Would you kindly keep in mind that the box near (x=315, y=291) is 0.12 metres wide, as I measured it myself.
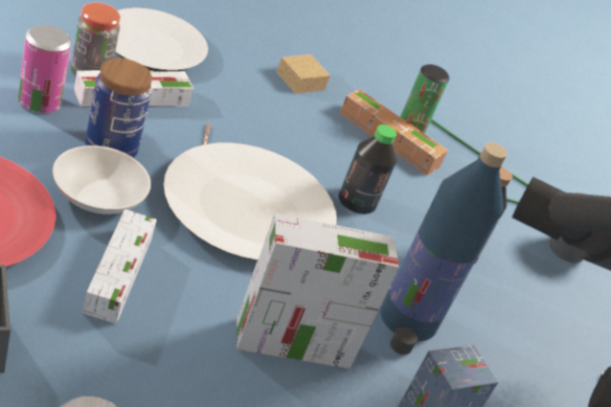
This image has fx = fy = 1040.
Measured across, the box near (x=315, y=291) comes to 0.12 metres.
